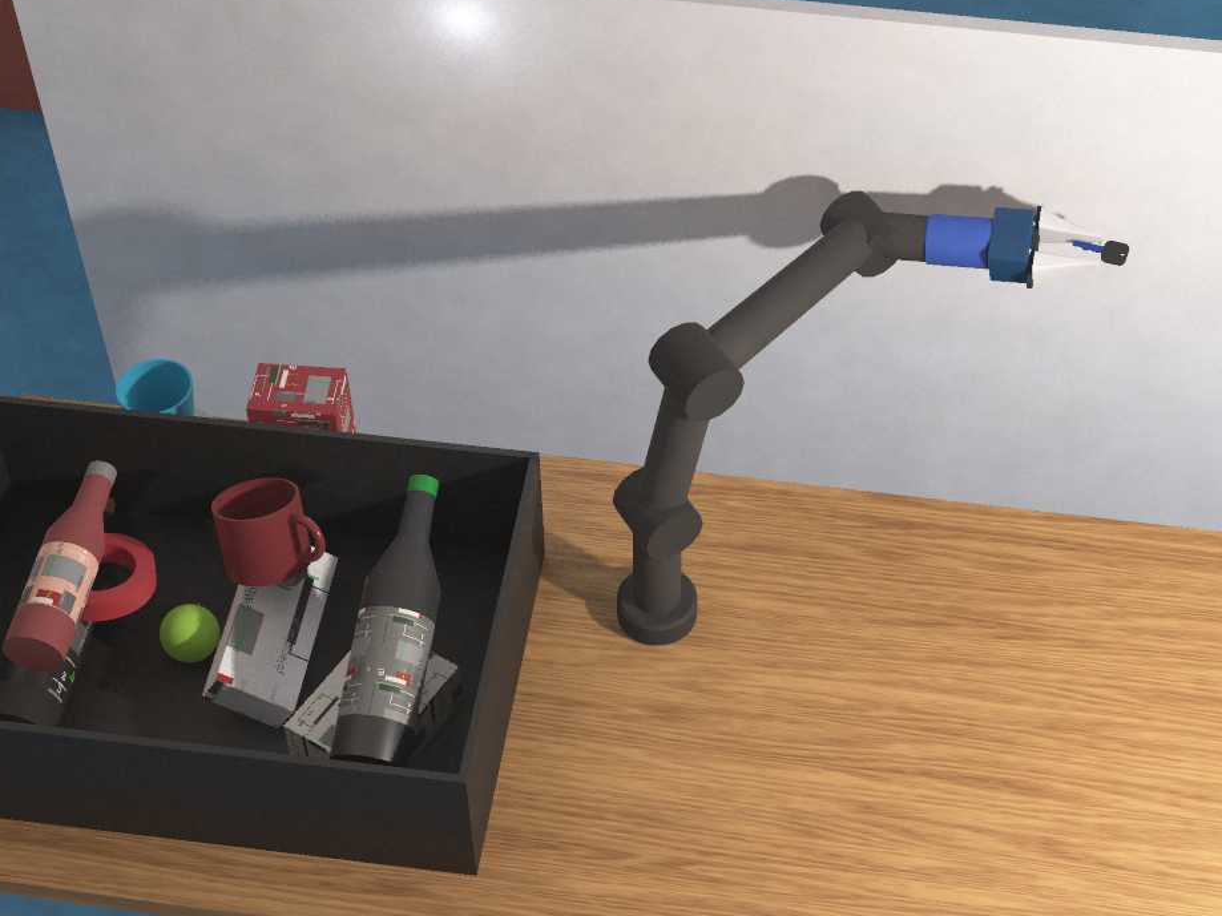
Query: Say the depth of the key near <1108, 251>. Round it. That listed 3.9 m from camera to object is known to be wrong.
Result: 2.4 m.
